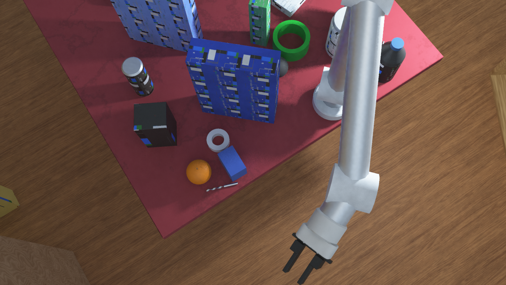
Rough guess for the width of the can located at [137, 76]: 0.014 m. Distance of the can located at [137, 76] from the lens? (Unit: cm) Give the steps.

Actual size ≈ 5.1 cm
Opposite edges: (128, 81), (147, 72)
Size in the image = √((147 − 128)² + (81 − 72)²) = 21 px
Focal length ≈ 480 px
Depth = focal length × actual size ÷ size in the image = 480 × 5.1 ÷ 21 = 116.6 cm
